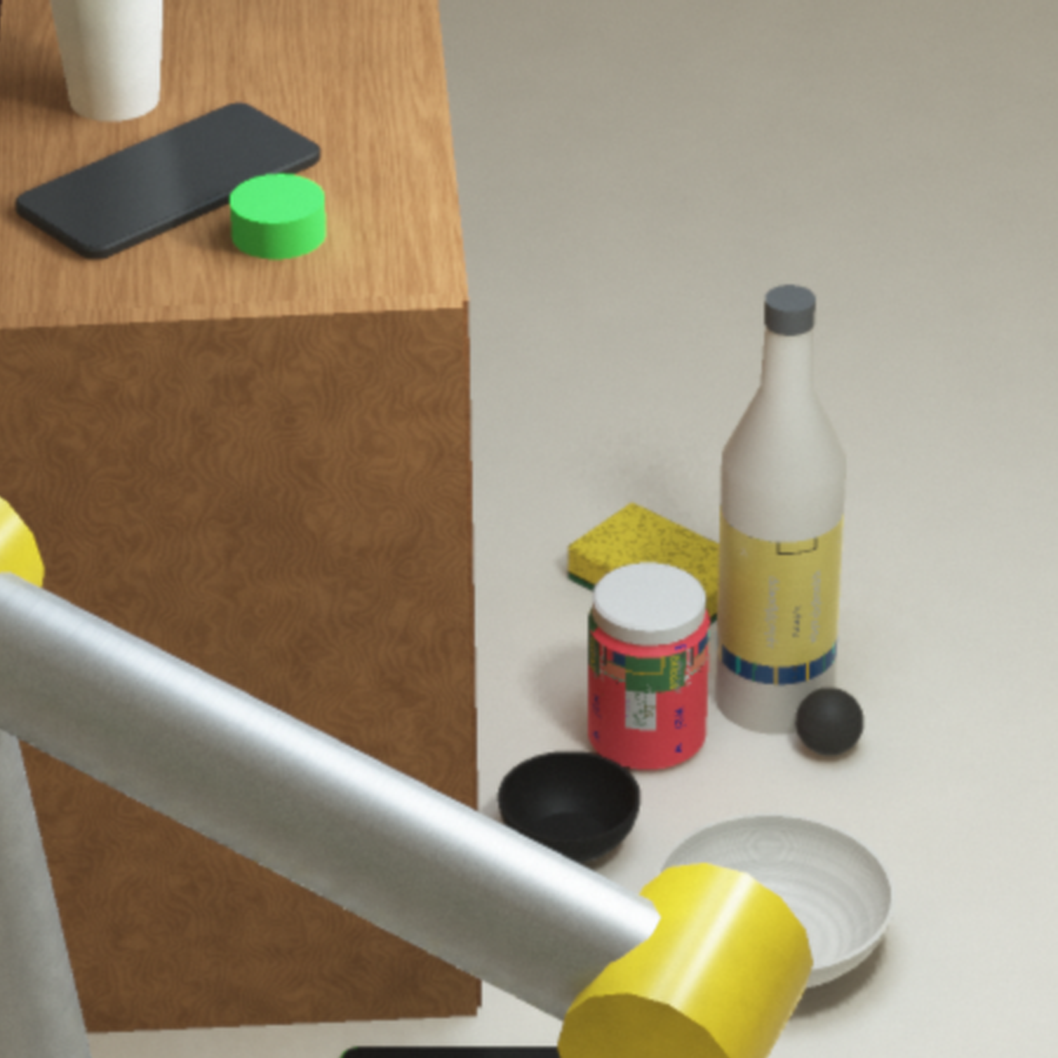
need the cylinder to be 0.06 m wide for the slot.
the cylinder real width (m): 0.05
